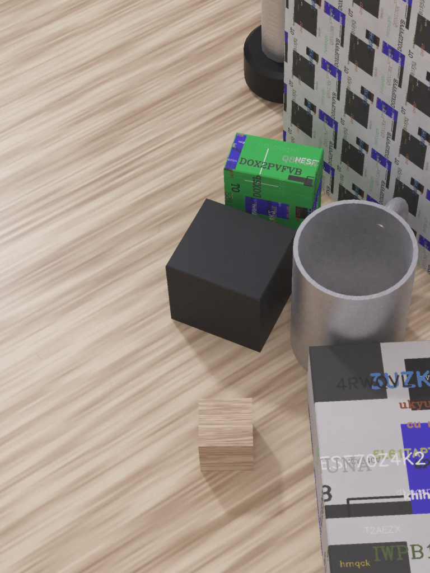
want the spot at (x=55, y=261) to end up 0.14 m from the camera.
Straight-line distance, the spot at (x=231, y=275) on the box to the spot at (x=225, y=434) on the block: 0.107 m.
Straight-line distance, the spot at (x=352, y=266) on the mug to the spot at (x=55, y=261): 0.22 m.
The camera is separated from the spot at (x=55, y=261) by 0.938 m.
